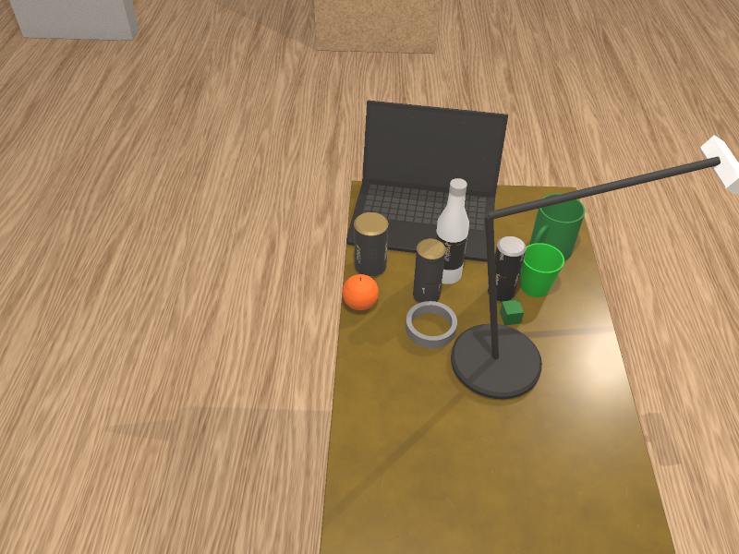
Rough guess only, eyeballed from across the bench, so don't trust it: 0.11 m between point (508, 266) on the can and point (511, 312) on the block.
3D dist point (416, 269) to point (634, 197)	1.54 m
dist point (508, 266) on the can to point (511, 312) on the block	0.09 m
